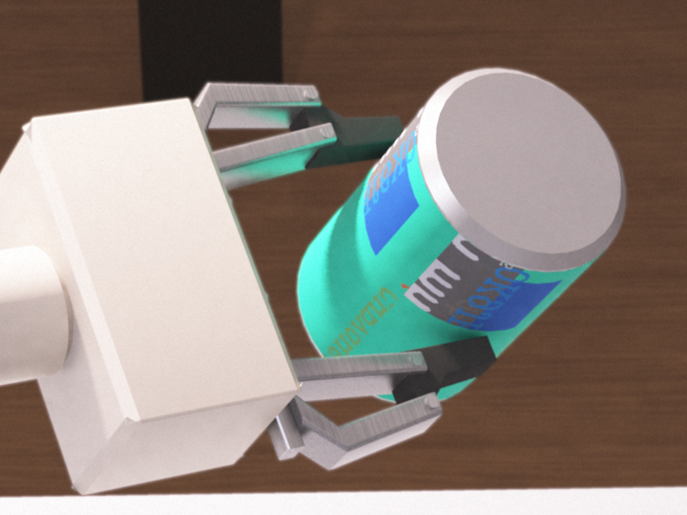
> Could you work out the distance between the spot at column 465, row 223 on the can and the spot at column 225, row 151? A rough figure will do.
It comes to 9 cm.
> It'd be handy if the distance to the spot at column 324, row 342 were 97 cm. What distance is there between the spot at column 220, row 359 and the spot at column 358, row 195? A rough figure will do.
Roughly 11 cm.
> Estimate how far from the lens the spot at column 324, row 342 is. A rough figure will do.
About 89 cm from the camera.
